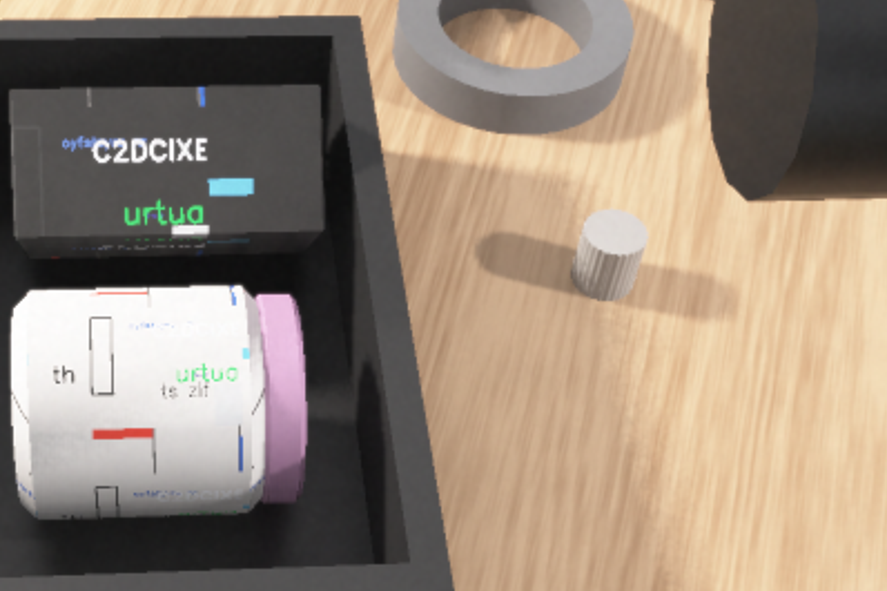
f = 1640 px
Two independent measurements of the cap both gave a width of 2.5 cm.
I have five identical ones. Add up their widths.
12.5 cm

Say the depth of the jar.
52.3 cm

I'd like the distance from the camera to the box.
58.6 cm

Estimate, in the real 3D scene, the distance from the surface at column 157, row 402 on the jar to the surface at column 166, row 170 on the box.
10.6 cm

